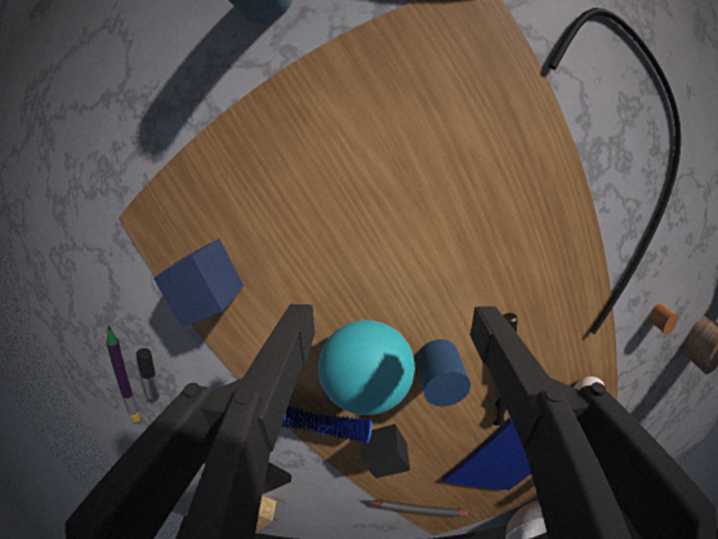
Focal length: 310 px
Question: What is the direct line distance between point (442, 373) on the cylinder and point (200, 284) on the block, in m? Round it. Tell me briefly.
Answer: Close to 0.15 m.

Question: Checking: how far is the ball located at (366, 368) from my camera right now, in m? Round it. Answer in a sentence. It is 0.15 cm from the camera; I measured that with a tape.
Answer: 0.15 cm can't be right. It looks like about 0.15 m.

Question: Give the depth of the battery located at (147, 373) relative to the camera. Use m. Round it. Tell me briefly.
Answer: Depth: 0.21 m.

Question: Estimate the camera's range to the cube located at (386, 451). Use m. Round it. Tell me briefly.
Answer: 0.21 m.

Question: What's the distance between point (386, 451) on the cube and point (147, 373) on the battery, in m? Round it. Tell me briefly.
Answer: Approximately 0.21 m.

